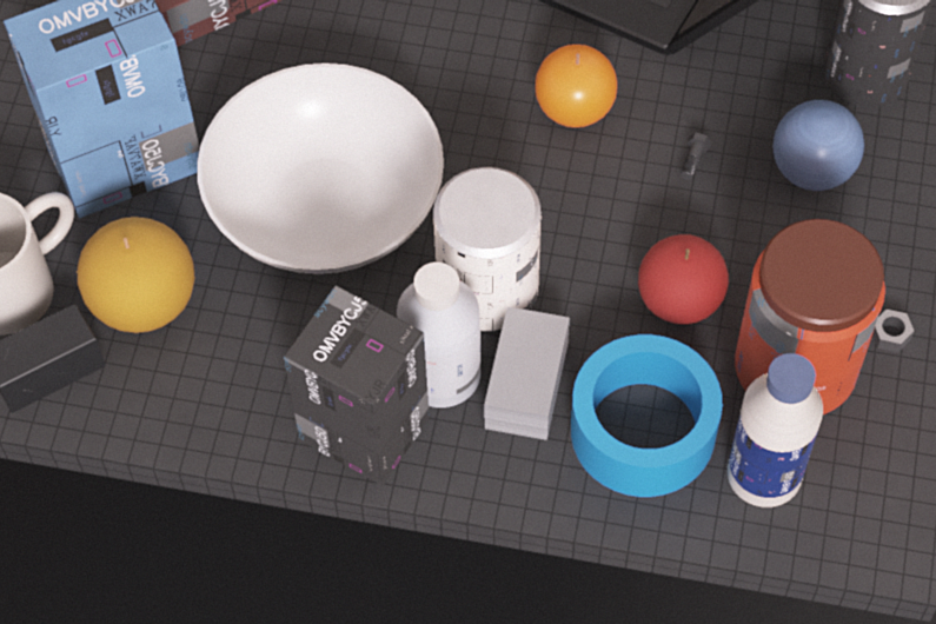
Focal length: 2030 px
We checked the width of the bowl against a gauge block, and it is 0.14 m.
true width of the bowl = 0.14 m
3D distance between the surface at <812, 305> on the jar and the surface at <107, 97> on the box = 0.4 m
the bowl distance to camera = 1.21 m
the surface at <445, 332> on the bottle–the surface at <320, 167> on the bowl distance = 0.19 m
